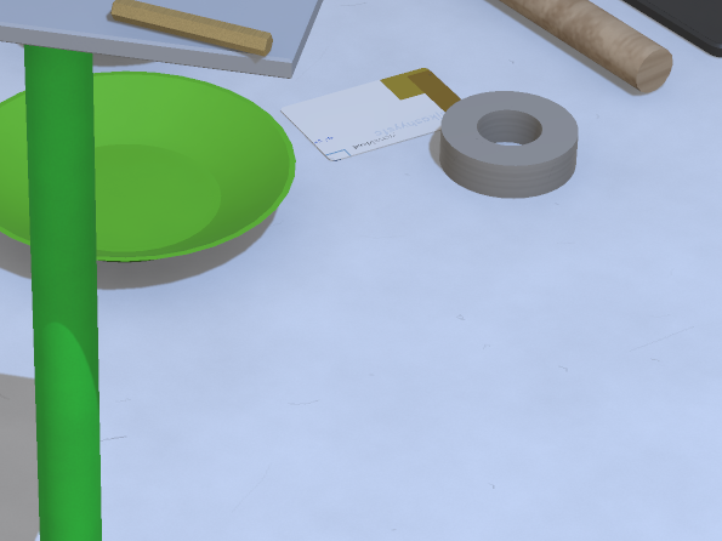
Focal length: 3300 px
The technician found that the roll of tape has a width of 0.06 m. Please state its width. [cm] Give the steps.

Actual size = 6.0 cm (as stated)
There's nothing to calculate: the width is 6.0 cm.
